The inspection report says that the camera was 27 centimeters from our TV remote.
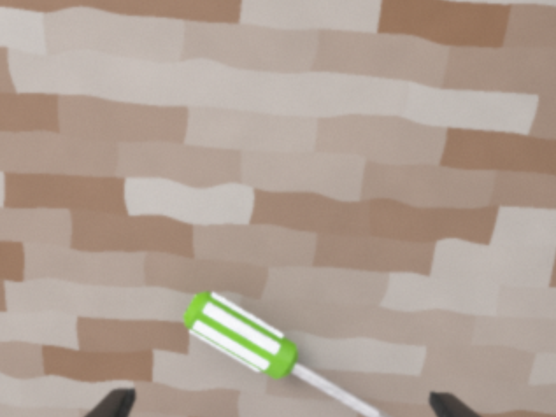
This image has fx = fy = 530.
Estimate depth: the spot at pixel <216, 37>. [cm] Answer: The scene depth at the spot at pixel <216, 37> is 20.1 cm.
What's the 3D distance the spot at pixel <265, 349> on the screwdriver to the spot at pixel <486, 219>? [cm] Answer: From the spot at pixel <265, 349> on the screwdriver to the spot at pixel <486, 219> it is 10 cm.
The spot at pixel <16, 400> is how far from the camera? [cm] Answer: The spot at pixel <16, 400> sits 21.8 cm from the camera.
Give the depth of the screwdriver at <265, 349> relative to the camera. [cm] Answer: The camera sees the screwdriver at <265, 349> at a depth of 20 cm.
